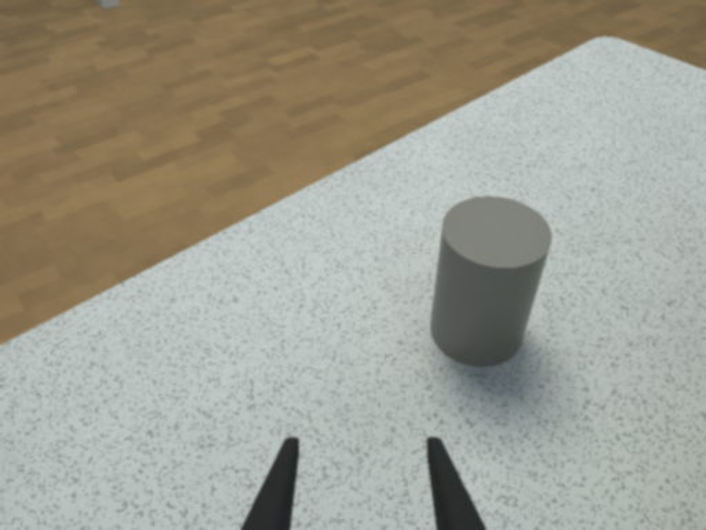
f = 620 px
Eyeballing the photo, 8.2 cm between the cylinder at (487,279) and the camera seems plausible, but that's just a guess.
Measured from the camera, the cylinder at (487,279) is 21.9 cm away.
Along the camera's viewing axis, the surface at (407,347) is 26.2 cm out.
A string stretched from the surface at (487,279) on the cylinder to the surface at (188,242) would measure 125 cm.
